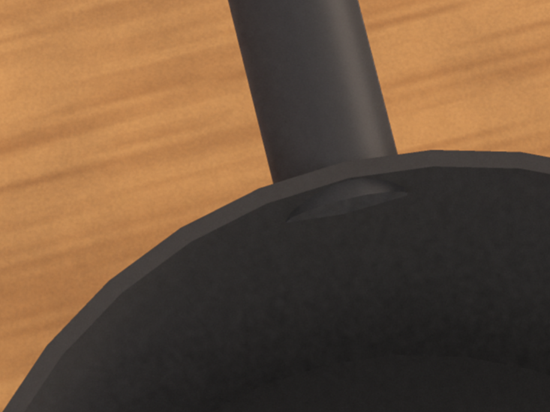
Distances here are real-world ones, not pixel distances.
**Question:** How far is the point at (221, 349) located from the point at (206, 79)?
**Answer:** About 8.1cm.

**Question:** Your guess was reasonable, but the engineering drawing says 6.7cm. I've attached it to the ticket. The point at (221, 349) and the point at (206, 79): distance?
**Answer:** 6.7cm.

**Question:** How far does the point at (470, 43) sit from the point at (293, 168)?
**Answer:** About 10cm.

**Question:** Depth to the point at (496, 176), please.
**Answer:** About 35cm.

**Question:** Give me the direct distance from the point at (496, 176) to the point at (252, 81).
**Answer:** About 3.7cm.

